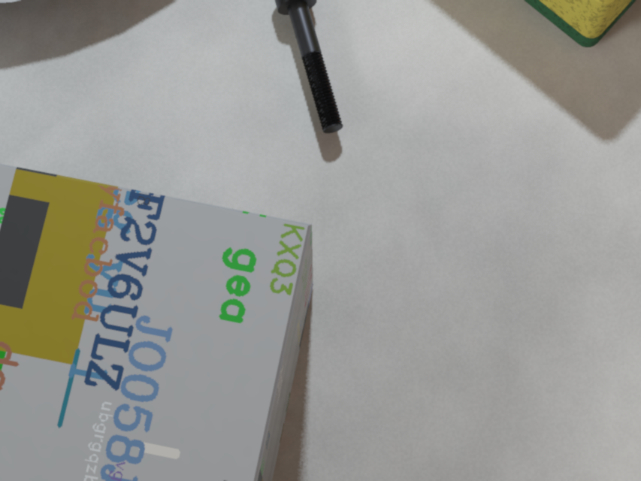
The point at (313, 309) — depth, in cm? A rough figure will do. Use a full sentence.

The z-distance from the camera to the point at (313, 309) is 45 cm.

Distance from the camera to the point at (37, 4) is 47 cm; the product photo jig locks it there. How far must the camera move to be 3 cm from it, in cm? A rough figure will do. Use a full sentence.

That comes to 44 cm.

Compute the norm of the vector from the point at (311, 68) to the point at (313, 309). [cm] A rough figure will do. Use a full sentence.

Measured point to point, the point at (311, 68) and the point at (313, 309) are 7 cm apart.

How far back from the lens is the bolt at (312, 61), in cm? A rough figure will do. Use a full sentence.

The range from the camera to the bolt at (312, 61) is 46 cm.

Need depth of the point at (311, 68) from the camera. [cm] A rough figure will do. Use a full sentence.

The z-distance from the camera to the point at (311, 68) is 46 cm.

